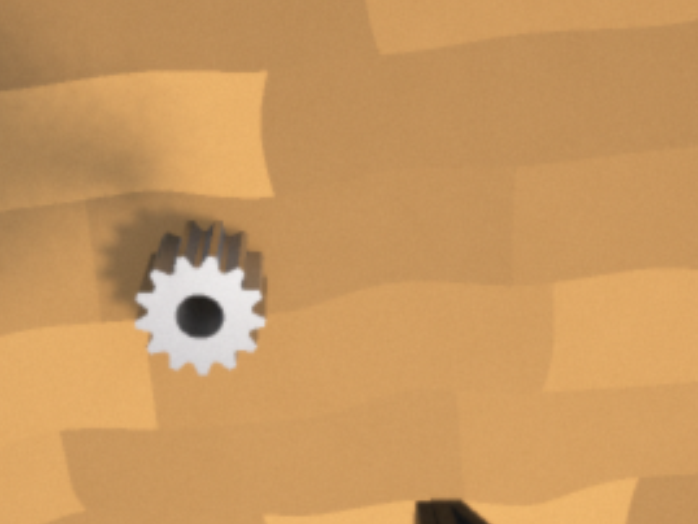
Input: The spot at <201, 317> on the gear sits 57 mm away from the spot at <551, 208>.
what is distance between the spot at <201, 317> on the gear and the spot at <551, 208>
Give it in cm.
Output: You said it's 5.7 cm.
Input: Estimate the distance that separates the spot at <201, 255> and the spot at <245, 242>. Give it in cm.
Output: It comes to 0.9 cm.
